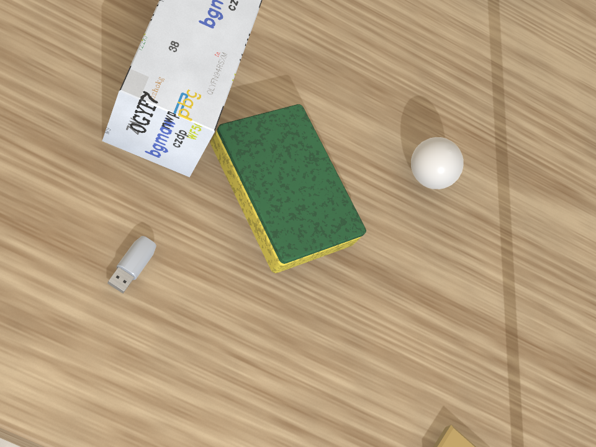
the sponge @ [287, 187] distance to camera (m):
0.619
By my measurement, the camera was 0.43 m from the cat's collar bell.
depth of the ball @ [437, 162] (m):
0.662
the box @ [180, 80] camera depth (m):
0.574
